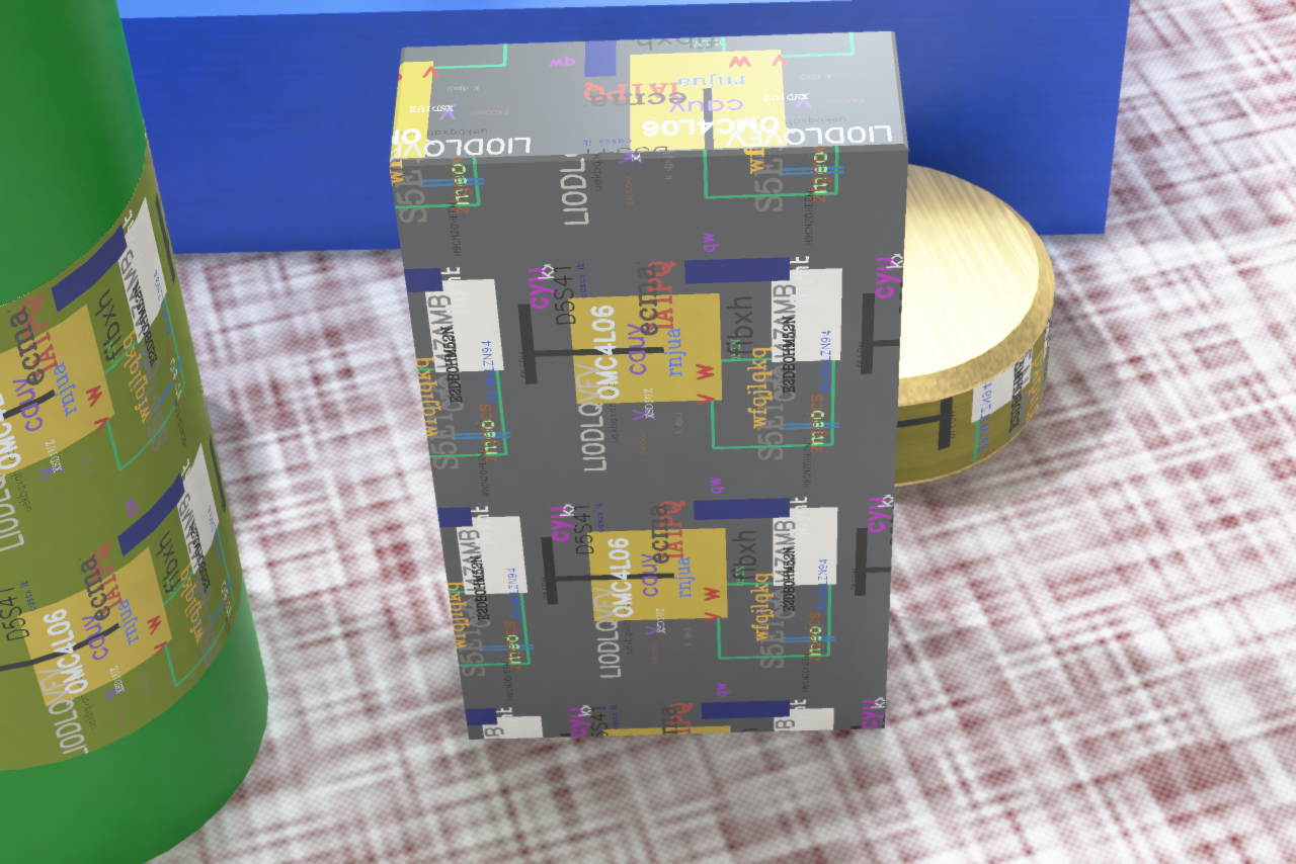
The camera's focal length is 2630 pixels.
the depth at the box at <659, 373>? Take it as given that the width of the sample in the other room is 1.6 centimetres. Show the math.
Actual span ≈ 8.9 cm
Endpoints: (422, 395), (898, 379)
Apparent span = √((898 − 422)² + (395 − 379)²) = 476 px
Distance from the camera = focal length × actual span / apparent span = 2630 × 8.9 / 476 = 49.2 cm
